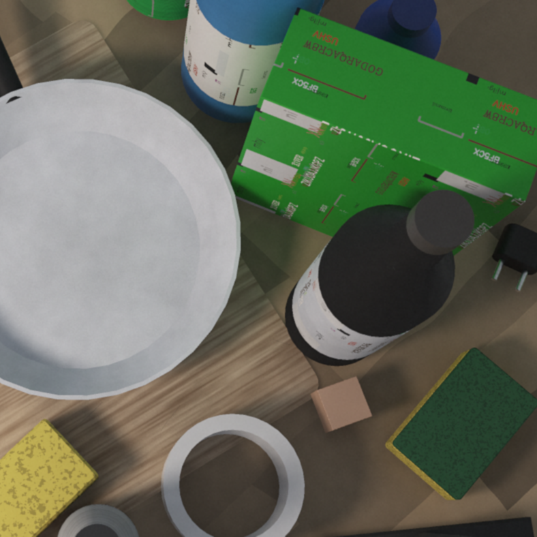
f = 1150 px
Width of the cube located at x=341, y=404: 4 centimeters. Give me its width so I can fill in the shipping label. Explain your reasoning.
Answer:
True size = 4.0 cm (from the question)
Answer: 4.0 cm
